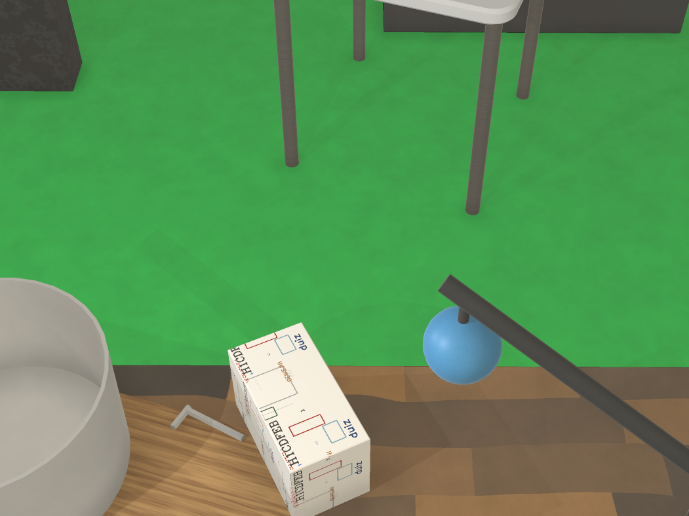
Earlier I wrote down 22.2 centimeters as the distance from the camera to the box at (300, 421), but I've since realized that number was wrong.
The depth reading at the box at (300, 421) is 76.1 centimeters.
